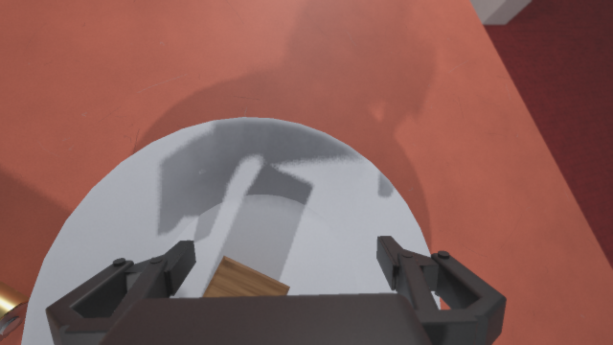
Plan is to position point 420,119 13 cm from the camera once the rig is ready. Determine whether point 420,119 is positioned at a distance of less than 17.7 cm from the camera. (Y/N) N.
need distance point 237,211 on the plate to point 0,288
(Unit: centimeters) ~10.1 cm.
